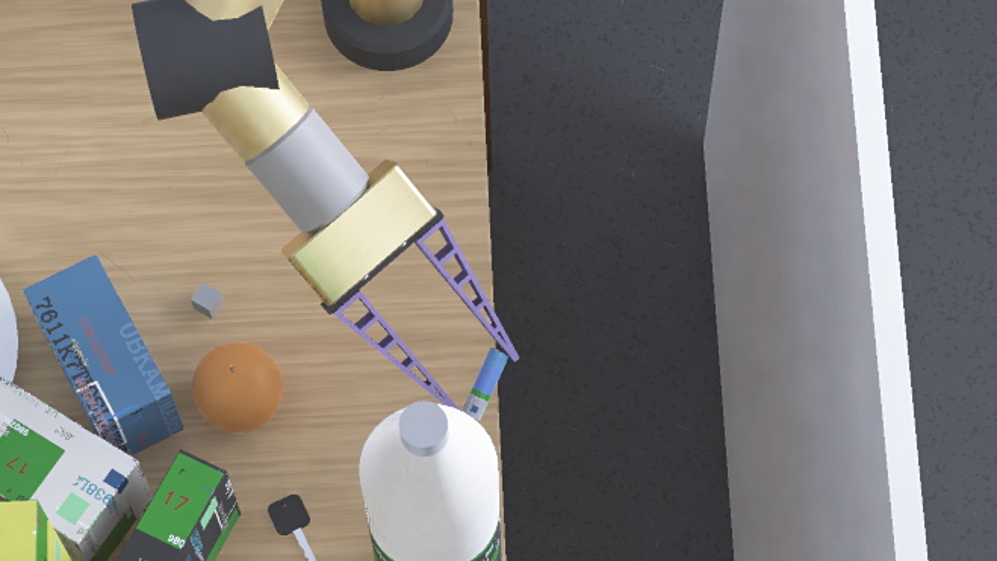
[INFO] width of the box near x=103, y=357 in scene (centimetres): 6
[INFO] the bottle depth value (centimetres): 160
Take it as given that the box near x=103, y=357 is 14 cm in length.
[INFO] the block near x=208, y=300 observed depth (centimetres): 191
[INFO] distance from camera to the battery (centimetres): 179
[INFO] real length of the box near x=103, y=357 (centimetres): 14
